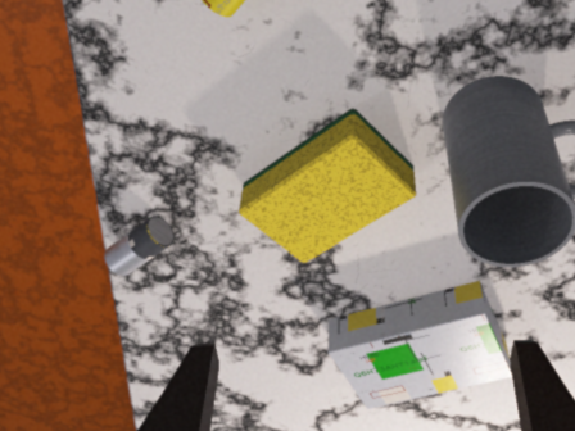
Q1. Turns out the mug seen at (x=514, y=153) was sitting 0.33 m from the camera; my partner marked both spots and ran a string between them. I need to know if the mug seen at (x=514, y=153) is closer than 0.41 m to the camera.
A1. Yes.

